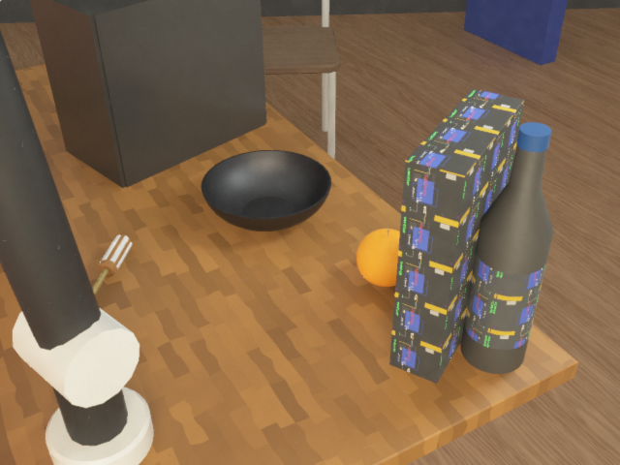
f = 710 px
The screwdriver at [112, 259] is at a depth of 98.1cm.
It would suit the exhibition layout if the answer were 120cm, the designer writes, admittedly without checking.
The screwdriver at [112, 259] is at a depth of 98.1cm.
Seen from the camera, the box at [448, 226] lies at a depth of 69.7cm.
